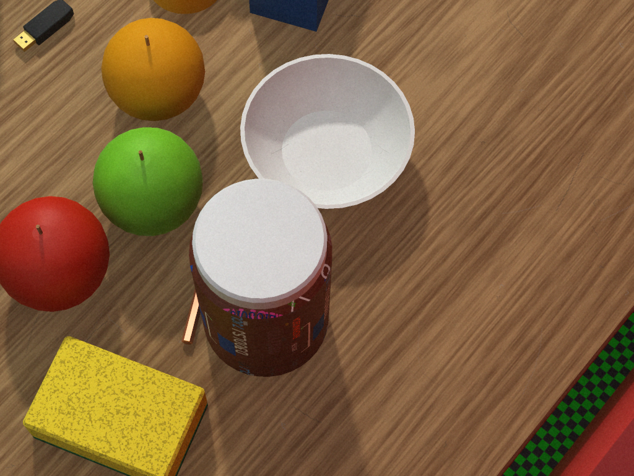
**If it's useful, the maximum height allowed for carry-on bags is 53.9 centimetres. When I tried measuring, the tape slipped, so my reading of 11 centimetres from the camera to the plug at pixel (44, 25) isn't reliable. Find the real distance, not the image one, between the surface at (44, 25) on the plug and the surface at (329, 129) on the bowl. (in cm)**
around 23 centimetres

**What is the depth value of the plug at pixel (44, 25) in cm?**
around 93.8 centimetres

